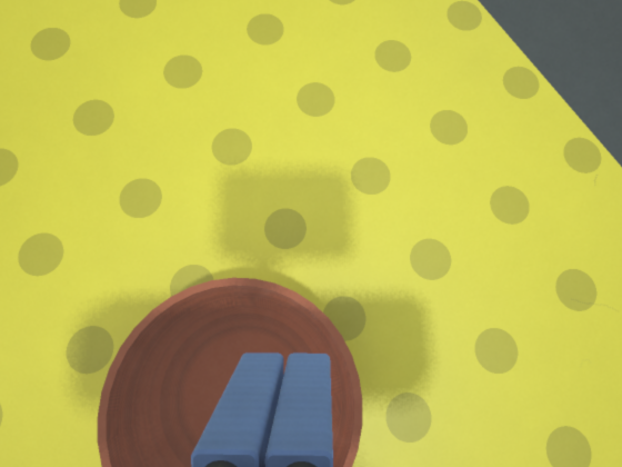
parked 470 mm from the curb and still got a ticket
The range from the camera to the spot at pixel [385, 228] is 171 mm.
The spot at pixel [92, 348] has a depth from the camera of 156 mm.
